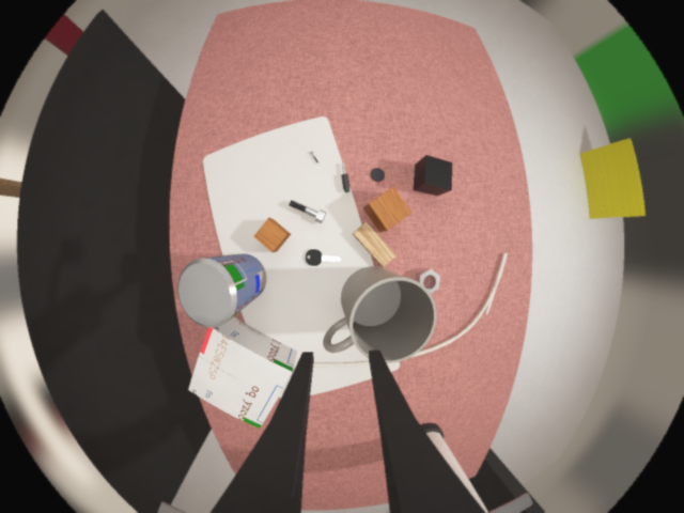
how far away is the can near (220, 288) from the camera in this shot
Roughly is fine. 0.18 m.
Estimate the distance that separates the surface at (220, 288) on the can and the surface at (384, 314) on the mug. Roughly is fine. 0.22 m.
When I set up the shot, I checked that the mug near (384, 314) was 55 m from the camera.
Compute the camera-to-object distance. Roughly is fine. That 55 m doesn't fit this picture. I'd estimate 0.32 m.
